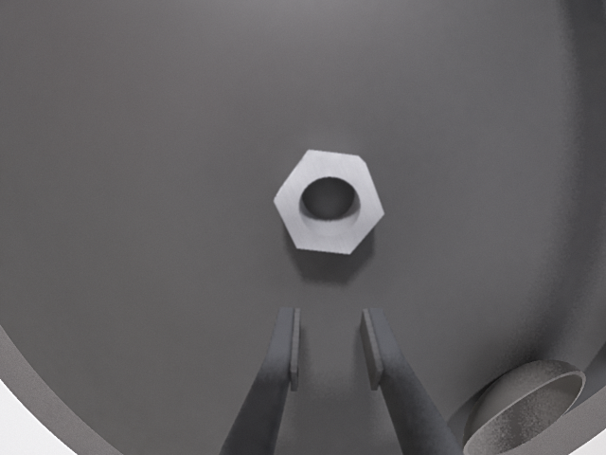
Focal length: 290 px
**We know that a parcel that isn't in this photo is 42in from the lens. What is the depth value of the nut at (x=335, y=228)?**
About 4.1in.

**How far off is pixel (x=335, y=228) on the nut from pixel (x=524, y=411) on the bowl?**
About 8.7in.

